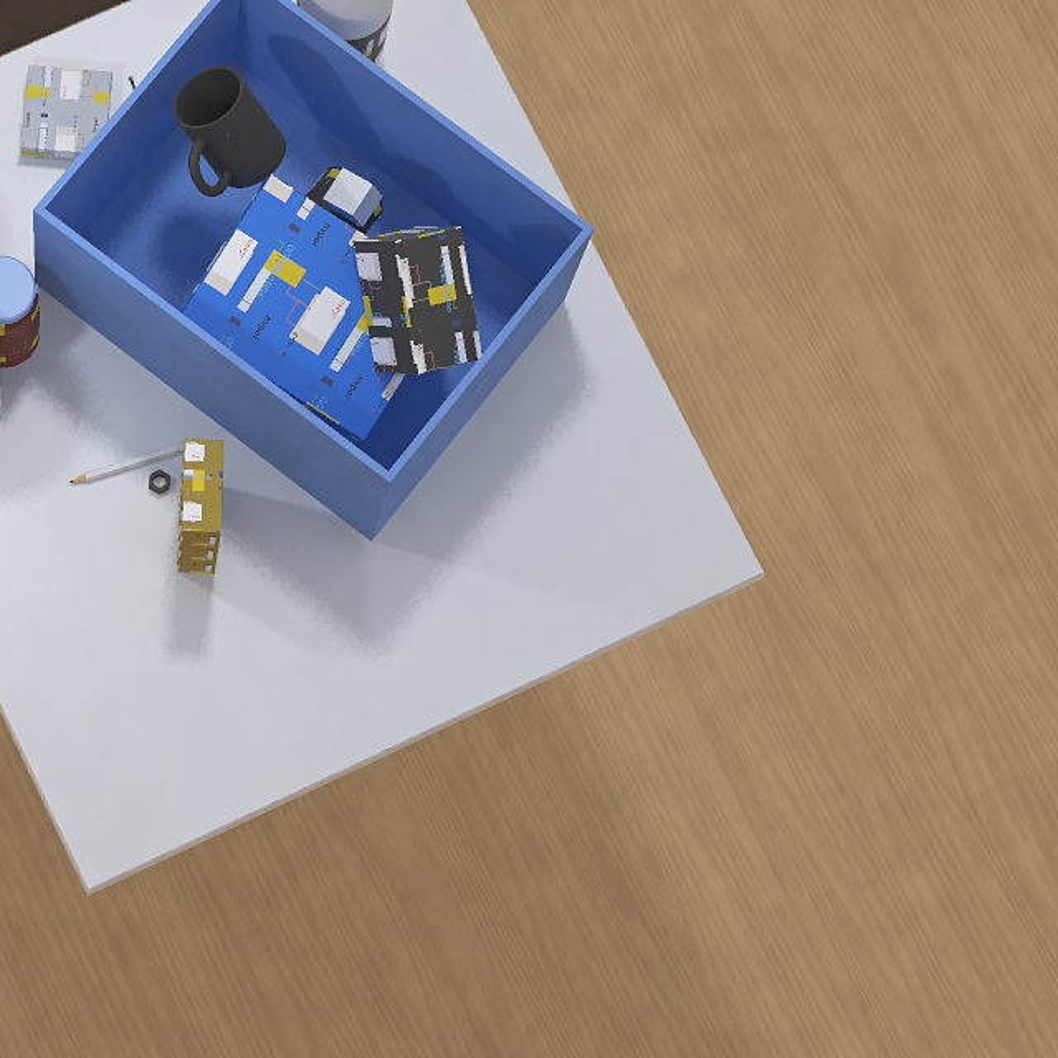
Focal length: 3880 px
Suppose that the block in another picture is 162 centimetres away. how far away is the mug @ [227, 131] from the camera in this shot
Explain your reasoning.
Actual span ≈ 7.4 cm
Endpoints: (190, 138), (268, 116)
Span in pixels = √((268 - 190)² + (138 - 116)²) = 81 px
Distance from the camera = focal length × actual span / span in pixels = 3880 × 7.4 / 81 = 354.5 cm
